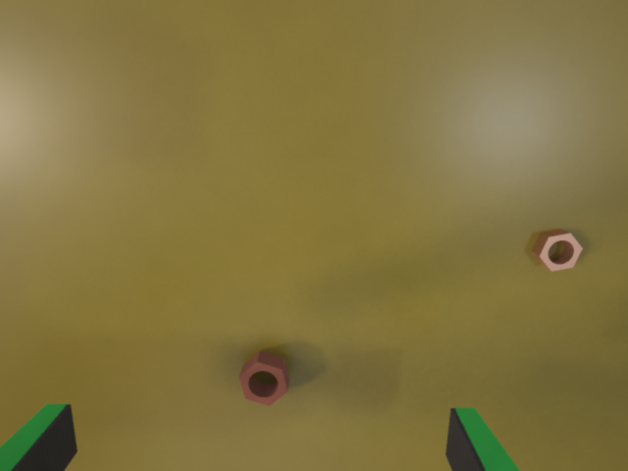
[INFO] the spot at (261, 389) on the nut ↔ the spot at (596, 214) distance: 10.6 centimeters
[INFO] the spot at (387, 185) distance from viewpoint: 11.9 centimeters
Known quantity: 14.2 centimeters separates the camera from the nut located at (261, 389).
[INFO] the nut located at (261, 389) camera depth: 14.2 centimeters
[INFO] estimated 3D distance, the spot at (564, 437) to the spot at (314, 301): 9.5 centimeters
